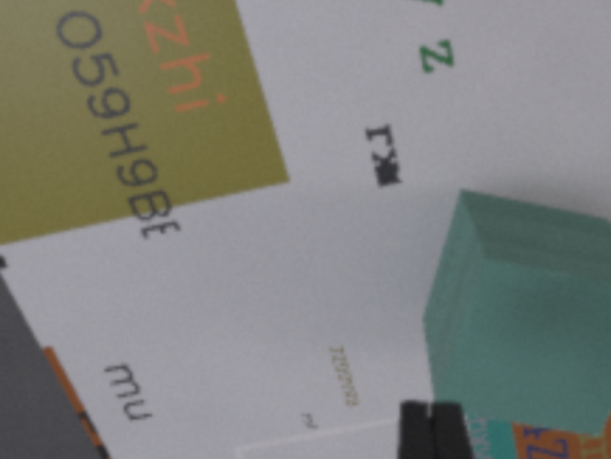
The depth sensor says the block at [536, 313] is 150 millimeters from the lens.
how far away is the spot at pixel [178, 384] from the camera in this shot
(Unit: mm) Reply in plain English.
The camera is 223 millimeters from the spot at pixel [178, 384].
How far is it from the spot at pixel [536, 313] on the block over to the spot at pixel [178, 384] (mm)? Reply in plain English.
Straight line: 124 millimeters.
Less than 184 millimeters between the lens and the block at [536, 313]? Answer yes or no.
Yes
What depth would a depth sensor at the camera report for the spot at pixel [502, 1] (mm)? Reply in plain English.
164 millimeters from the camera.
